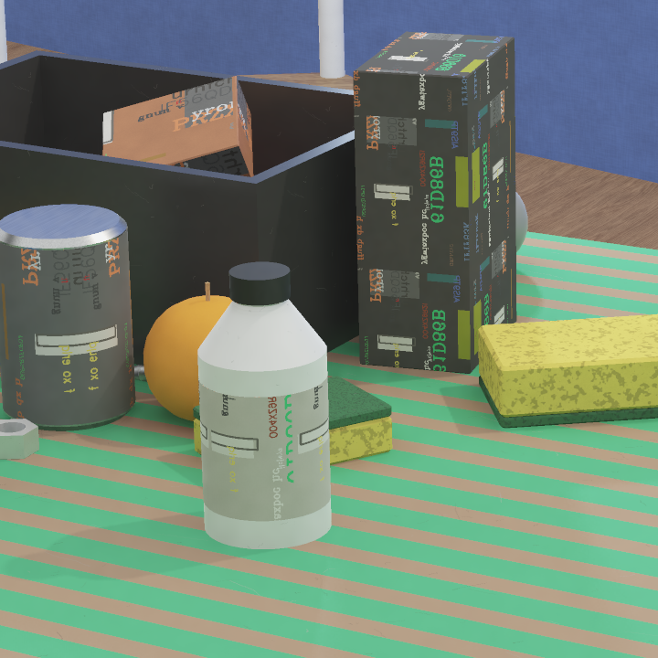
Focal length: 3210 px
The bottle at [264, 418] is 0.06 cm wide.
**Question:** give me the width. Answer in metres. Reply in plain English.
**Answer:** 0.06 cm can't be right. It looks like about 0.06 m.

